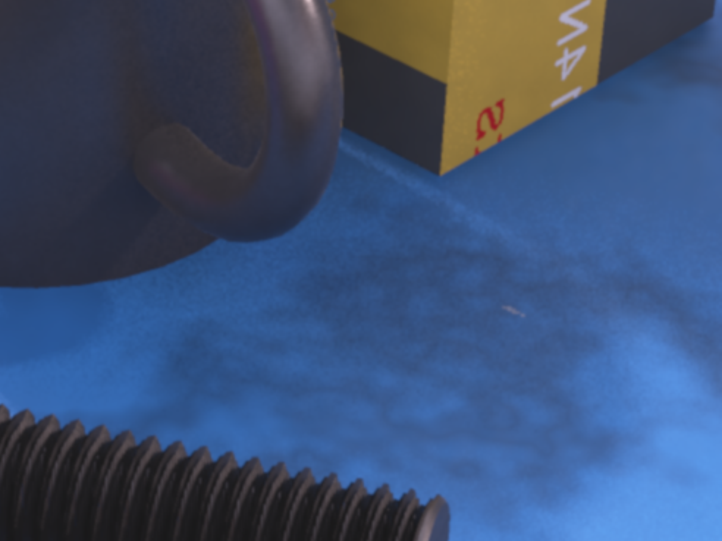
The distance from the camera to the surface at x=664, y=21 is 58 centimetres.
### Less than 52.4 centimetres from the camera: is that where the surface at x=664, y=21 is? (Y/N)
N.

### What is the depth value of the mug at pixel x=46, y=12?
48.4 centimetres.

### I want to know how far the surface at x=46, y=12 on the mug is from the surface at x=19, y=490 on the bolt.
8.6 centimetres.

